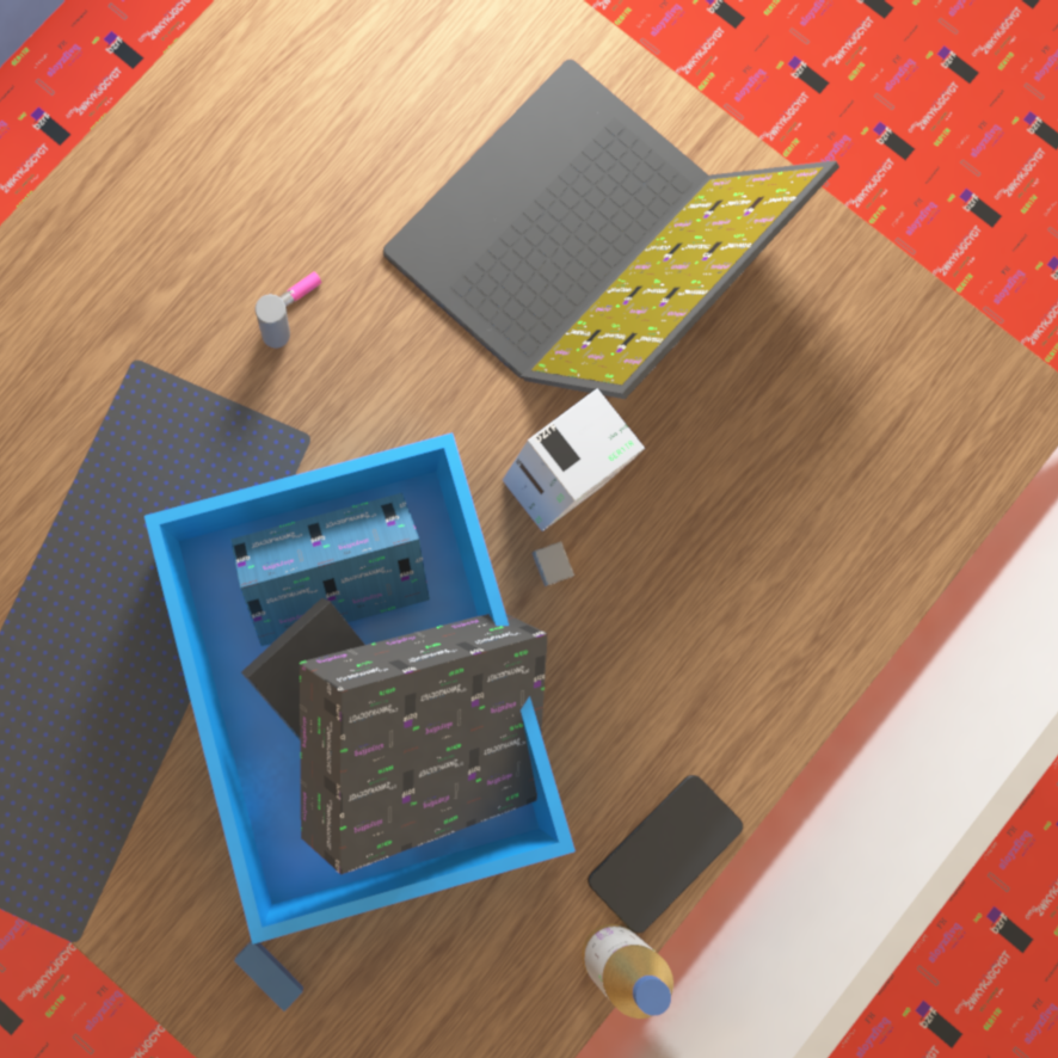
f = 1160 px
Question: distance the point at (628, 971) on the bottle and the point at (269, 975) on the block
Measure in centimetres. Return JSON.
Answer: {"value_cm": 34.3}

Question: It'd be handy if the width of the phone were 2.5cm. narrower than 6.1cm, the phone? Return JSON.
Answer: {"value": false}

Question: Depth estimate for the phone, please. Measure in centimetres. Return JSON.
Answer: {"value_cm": 115.7}

